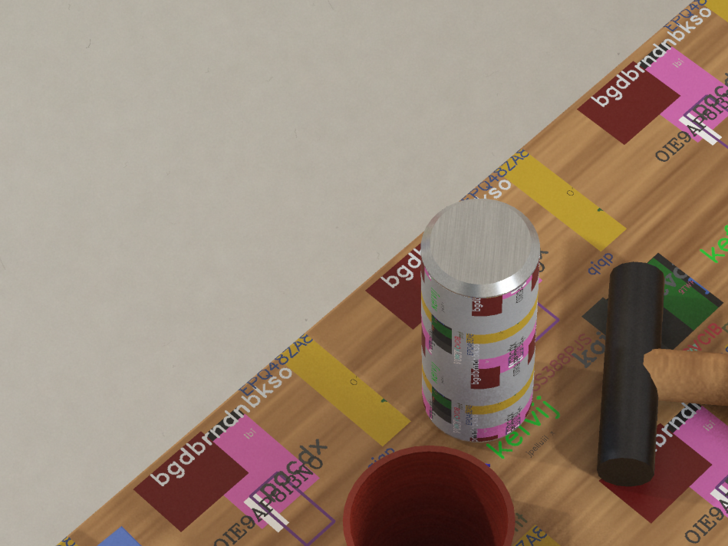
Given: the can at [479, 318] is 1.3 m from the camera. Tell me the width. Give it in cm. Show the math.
Distance ≈ 130.0 cm (your figure)
Edges: (421, 320), (536, 320)
Span in the image = 536 − 421 = 115 px
Focal length ≈ 2880 px
Real span = distance × span in the image ÷ focal length = 130.0 × 115 ÷ 2880 = 5.2 cm
